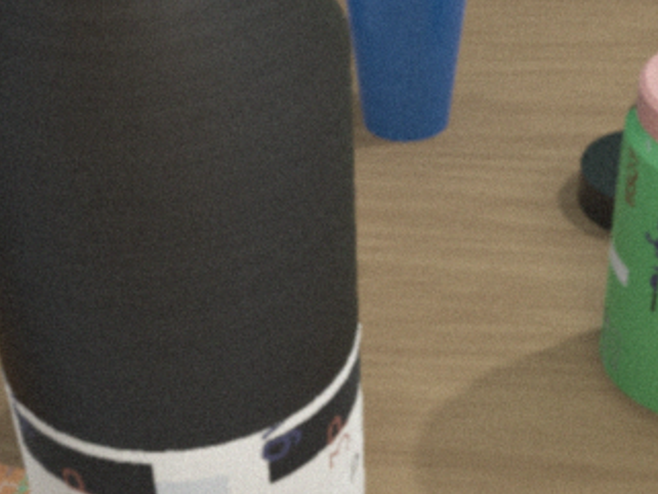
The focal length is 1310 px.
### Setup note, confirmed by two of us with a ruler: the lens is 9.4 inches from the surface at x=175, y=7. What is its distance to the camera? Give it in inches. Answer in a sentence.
The z-distance from the camera to the surface at x=175, y=7 is 9.4 inches.

